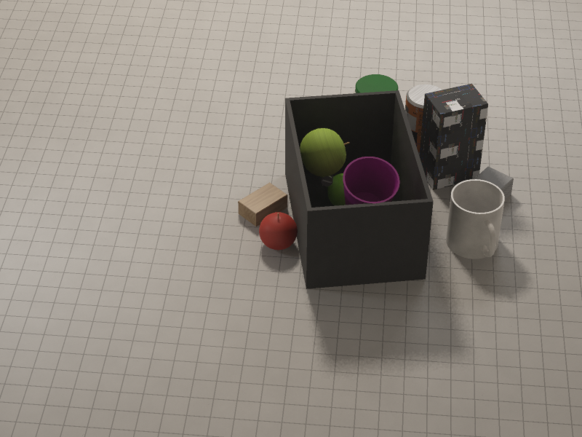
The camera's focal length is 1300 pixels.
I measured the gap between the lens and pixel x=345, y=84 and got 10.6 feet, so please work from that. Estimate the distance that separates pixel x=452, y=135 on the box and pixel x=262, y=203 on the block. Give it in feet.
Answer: It comes to 1.4 feet.
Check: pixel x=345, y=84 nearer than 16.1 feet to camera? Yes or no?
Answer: yes
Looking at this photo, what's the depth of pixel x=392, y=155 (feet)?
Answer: 9.6 feet from the camera.
